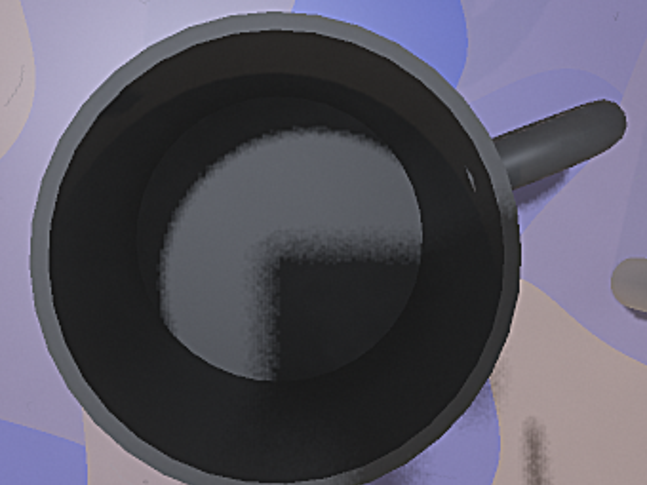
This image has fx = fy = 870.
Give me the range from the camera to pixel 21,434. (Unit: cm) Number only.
23.4
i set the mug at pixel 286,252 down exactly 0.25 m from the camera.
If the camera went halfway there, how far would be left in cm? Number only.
12.5
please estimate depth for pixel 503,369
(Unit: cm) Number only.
25.9
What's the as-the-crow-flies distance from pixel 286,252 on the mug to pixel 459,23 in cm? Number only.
8.4
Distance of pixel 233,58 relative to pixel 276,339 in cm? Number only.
9.9
